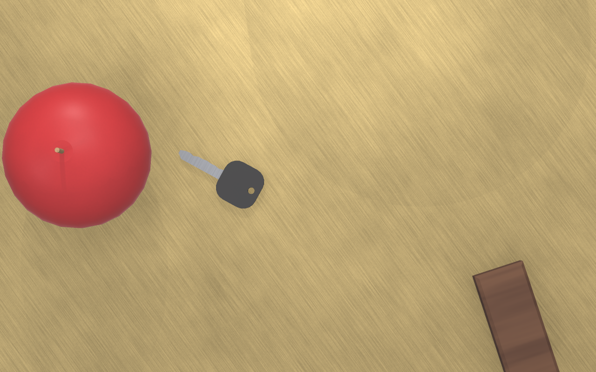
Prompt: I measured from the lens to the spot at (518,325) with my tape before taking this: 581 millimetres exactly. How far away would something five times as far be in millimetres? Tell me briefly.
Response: That would be 2905 millimetres.

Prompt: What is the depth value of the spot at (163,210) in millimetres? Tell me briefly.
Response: That's 595 millimetres.

